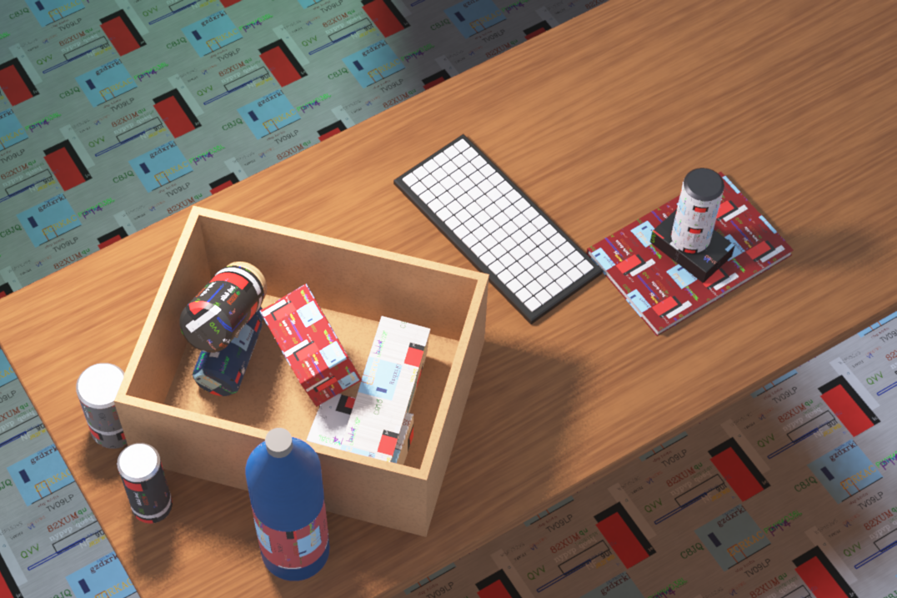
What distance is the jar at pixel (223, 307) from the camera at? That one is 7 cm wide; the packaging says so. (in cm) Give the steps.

True size ≈ 7.0 cm, as given
Opposite edges: (203, 288), (243, 324)
Apparent size = √((243 - 203)² + (324 - 288)²) = 54 px
Focal length ≈ 1760 px
Distance = focal length · true size / apparent size = 1760 · 7.0 / 54 = 228.1 cm
